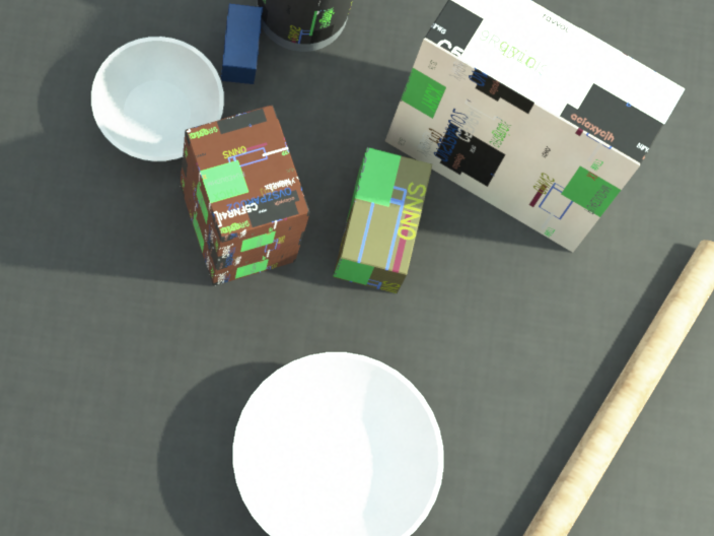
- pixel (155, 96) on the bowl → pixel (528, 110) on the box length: 1 foot.
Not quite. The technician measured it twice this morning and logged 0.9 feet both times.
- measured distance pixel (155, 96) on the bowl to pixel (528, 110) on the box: 0.9 feet.
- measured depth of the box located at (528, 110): 3.8 feet.
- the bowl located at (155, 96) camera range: 4.3 feet.
